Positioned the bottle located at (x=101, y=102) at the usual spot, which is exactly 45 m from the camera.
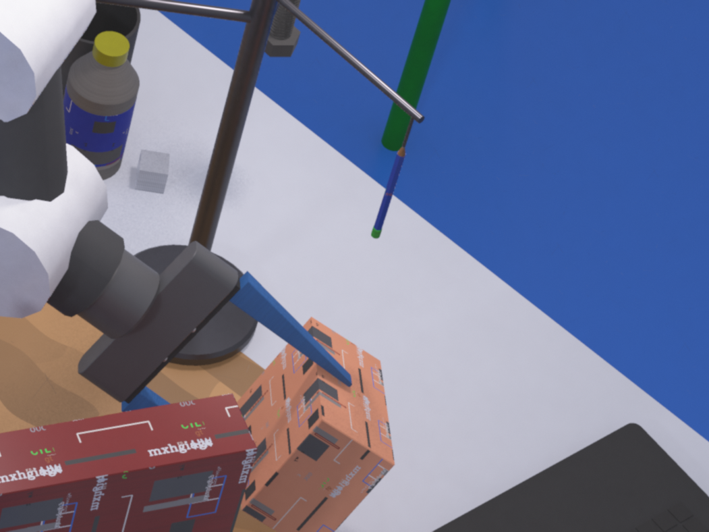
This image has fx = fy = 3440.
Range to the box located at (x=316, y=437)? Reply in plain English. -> That's 2.61 m.
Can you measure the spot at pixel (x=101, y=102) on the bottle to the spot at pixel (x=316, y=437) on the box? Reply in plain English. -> approx 0.46 m
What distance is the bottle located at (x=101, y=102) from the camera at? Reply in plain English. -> Roughly 2.94 m. The 45 m figure must have the wrong number or unit.
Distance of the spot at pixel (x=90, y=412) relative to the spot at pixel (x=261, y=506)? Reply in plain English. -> My estimate is 0.26 m.
